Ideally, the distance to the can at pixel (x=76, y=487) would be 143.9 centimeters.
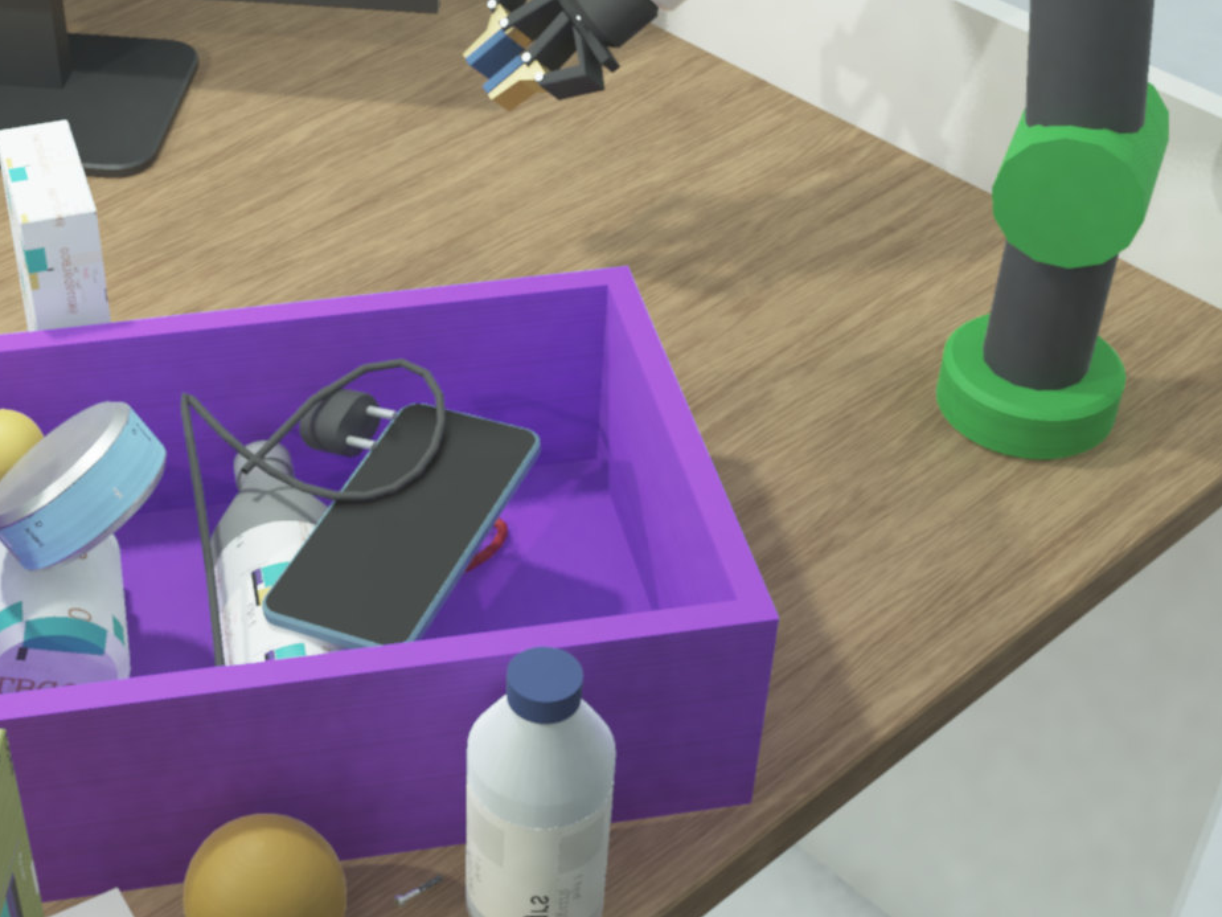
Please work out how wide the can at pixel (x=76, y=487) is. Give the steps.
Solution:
Depth ≈ 92.9 cm
Edges: (7, 547), (145, 426)
Size in the image = sqrt((145 - 7)^2 + (547 - 426)^2) = 184 px
Focal length ≈ 2060 px
Actual size = depth * size in the image / focal length = 92.9 * 184 / 2060 = 8.3 cm
